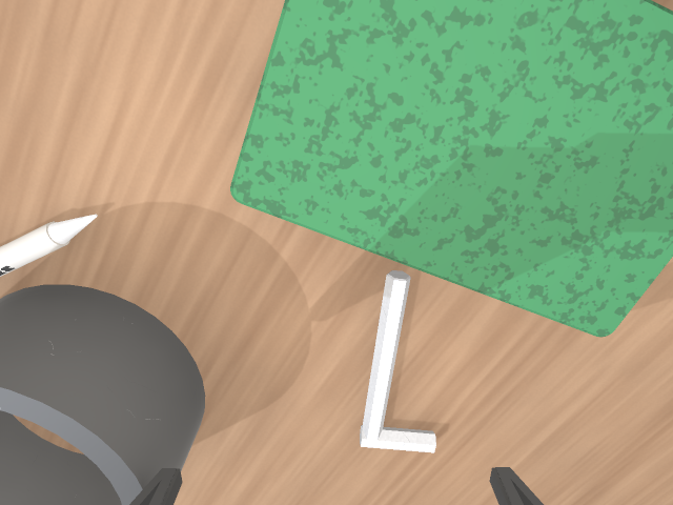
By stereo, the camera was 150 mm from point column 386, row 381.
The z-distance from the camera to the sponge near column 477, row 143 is 98 mm.
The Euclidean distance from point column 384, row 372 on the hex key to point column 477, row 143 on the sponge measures 89 mm.
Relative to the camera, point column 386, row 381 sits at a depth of 150 mm.
